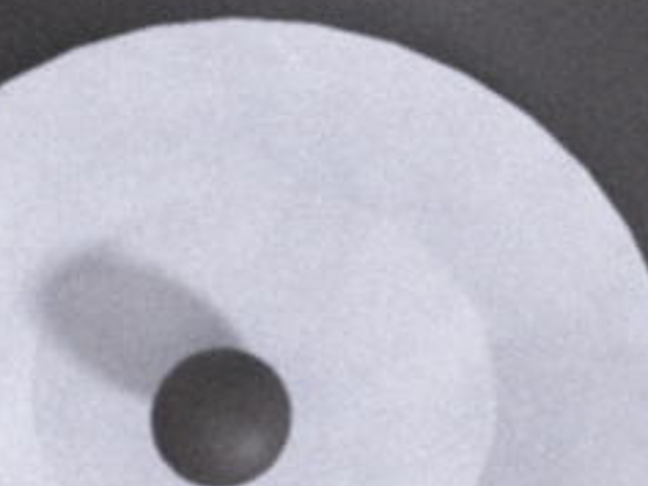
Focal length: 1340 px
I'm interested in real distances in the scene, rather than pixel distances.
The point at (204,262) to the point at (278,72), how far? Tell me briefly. The distance is about 66 mm.
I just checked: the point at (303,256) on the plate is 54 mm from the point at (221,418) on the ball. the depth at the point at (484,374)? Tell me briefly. 405 mm.
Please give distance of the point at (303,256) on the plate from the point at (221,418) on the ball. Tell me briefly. From what you told me, 54 mm.
